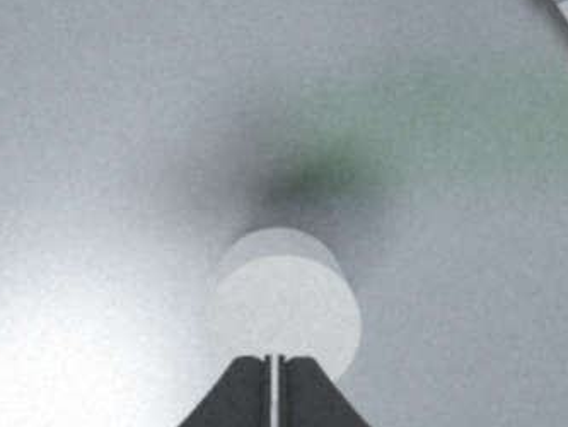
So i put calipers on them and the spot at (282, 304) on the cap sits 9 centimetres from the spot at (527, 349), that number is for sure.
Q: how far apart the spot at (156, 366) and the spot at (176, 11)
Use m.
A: Around 0.103 m
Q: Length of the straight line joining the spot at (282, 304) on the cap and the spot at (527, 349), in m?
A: 0.09 m
